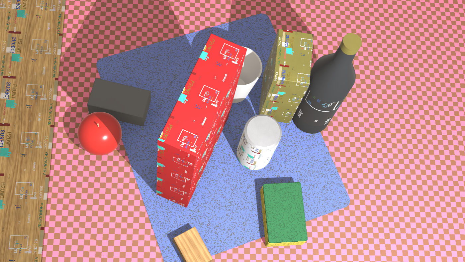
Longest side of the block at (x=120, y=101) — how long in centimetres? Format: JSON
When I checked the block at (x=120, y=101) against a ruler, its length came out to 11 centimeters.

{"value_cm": 11}

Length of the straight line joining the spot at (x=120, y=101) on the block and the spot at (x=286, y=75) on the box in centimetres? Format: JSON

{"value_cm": 31.9}

